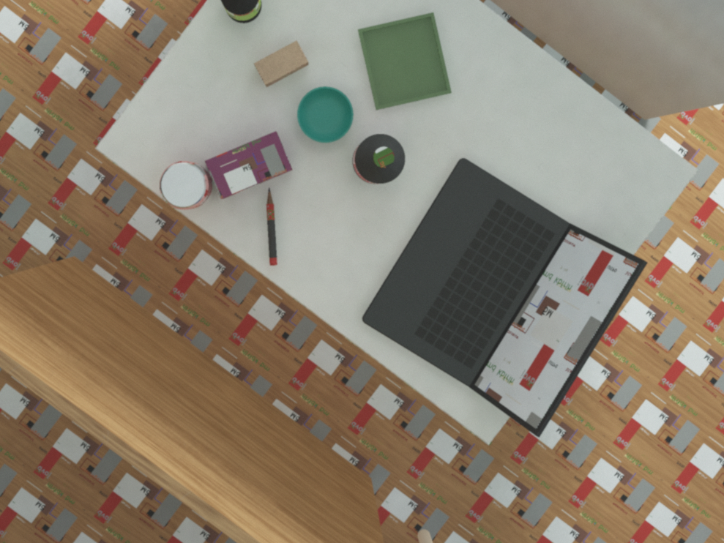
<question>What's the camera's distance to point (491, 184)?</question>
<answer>2.38 m</answer>
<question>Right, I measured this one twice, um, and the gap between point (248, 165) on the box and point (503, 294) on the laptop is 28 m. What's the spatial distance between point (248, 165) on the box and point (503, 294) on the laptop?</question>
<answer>28 m can't be right. It looks like about 0.47 m.</answer>
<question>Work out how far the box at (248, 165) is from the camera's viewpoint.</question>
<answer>2.31 m</answer>
